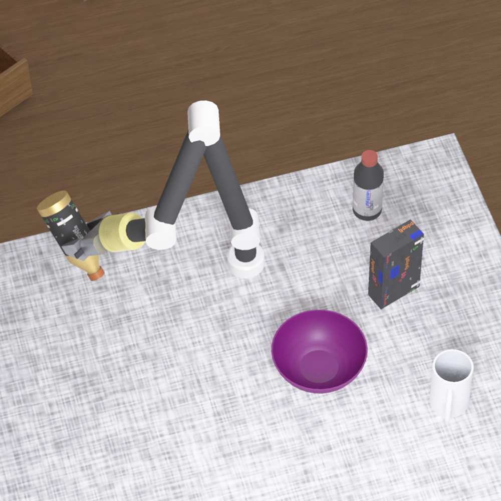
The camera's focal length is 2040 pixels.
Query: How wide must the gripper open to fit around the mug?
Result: 0.07 meters
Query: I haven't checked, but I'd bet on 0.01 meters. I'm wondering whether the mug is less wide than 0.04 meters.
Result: Nope
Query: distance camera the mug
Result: 3.53 meters
